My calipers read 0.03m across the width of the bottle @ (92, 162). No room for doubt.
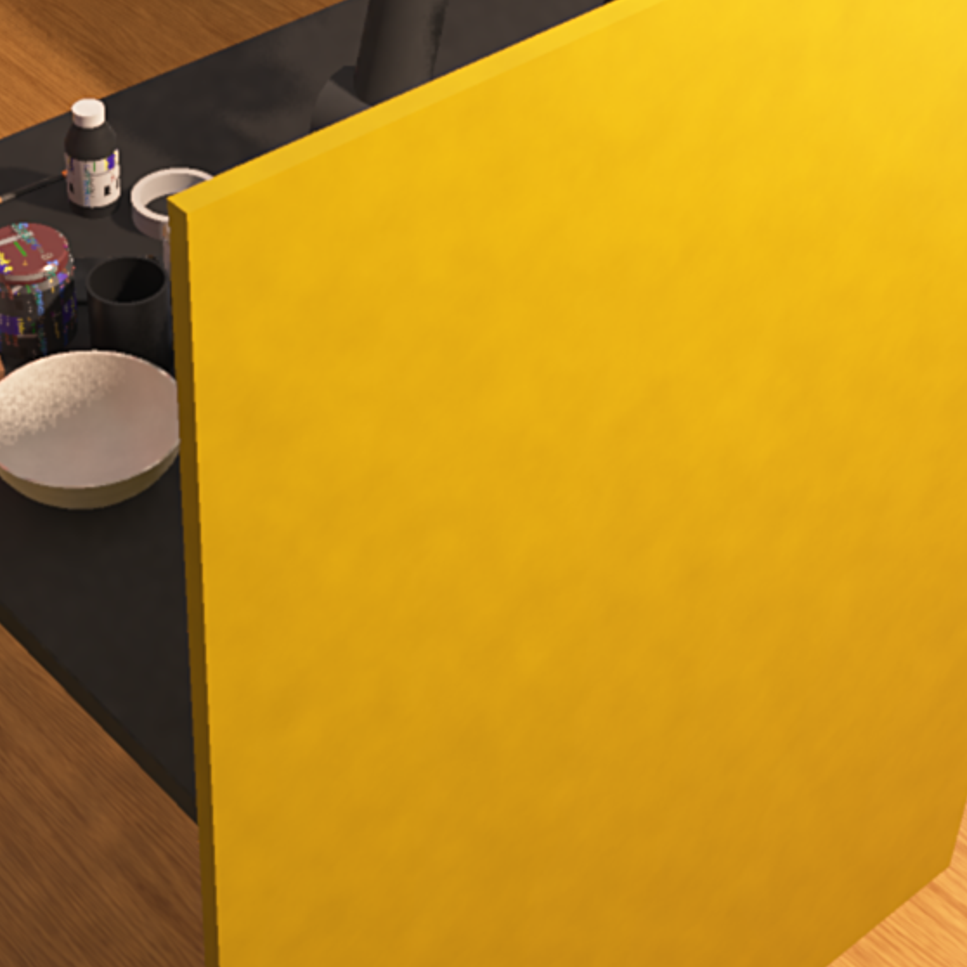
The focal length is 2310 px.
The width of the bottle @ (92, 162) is 0.03m.
